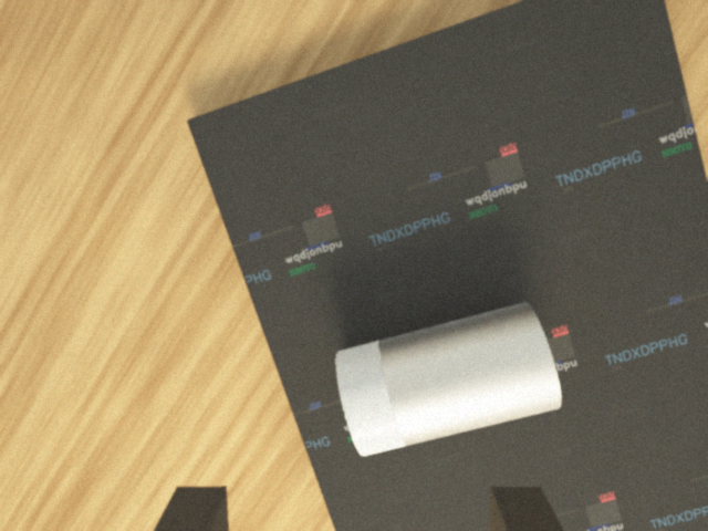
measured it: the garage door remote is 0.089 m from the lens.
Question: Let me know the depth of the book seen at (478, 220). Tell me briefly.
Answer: Somewhere near 0.185 m.

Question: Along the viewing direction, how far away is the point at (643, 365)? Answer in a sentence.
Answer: It's 0.19 m away.

